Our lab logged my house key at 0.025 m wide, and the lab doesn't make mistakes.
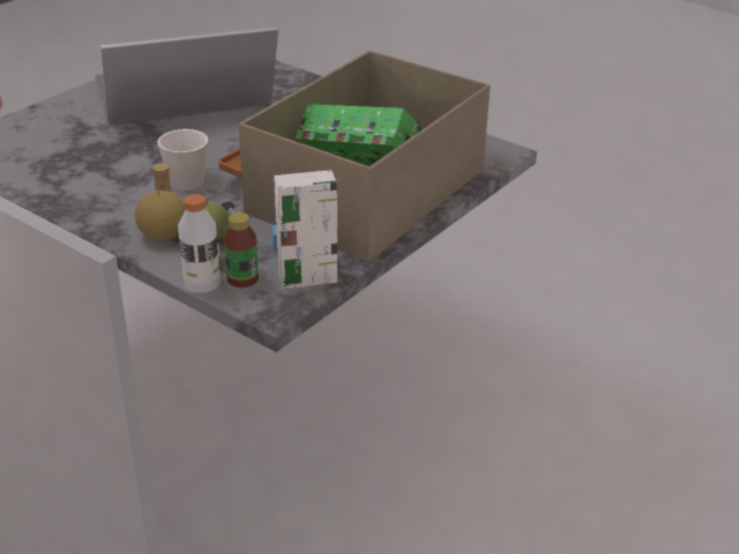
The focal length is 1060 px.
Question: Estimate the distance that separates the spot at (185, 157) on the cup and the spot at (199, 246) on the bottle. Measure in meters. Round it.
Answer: About 0.3 m

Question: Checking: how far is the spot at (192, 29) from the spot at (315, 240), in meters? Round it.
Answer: About 3 m

